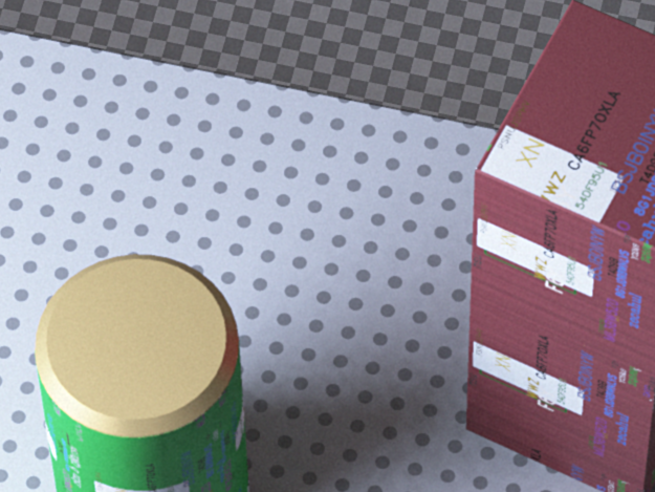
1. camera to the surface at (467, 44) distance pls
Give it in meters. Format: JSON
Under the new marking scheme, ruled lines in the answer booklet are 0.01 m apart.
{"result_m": 2.48}
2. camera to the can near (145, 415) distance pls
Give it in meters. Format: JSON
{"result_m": 1.43}
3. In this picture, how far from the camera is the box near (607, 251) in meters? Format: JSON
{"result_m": 1.39}
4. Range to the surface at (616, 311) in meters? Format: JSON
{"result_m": 1.42}
